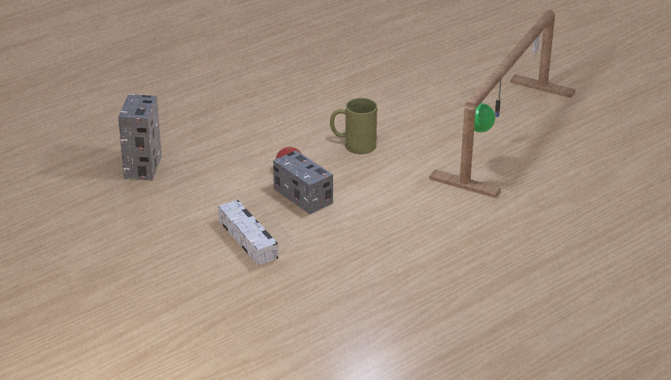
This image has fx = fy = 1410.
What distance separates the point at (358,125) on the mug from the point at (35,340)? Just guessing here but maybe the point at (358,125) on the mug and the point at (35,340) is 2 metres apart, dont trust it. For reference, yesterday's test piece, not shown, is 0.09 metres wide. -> ~0.92 metres
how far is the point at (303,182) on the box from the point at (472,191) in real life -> ~0.39 metres
